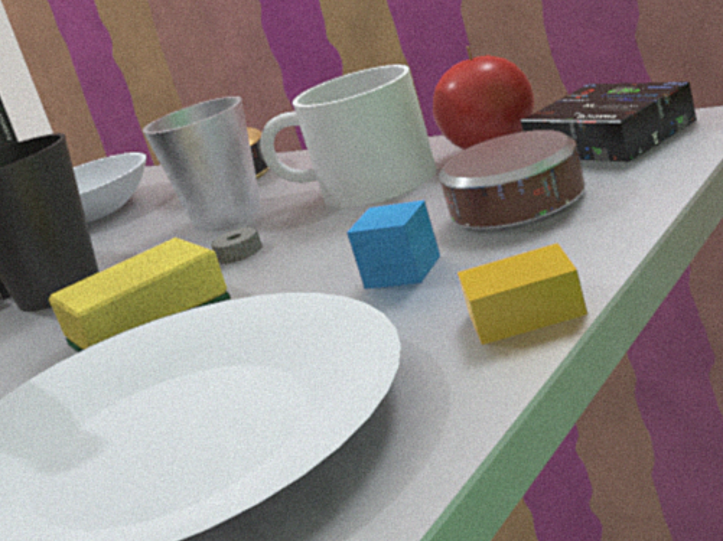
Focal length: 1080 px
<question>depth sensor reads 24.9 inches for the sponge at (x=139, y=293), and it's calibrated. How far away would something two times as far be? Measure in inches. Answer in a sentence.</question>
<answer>It works out to 49.8 inches.</answer>
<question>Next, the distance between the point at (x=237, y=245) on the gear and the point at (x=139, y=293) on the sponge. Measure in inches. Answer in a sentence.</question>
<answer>The straight-line distance between the point at (x=237, y=245) on the gear and the point at (x=139, y=293) on the sponge is 4.4 inches.</answer>
